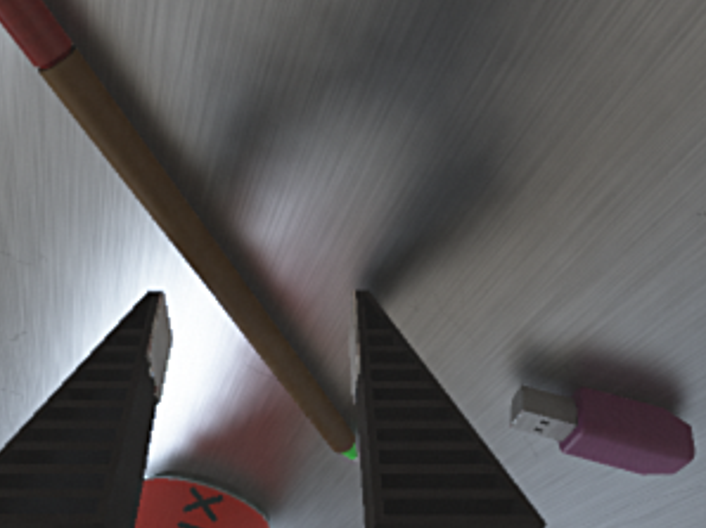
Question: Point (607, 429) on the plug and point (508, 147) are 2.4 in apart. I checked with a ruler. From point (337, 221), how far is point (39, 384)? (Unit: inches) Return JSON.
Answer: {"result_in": 4.7}

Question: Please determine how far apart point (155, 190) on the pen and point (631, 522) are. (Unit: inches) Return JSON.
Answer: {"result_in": 5.5}

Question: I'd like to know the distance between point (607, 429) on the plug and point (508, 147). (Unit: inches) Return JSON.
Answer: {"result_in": 2.4}

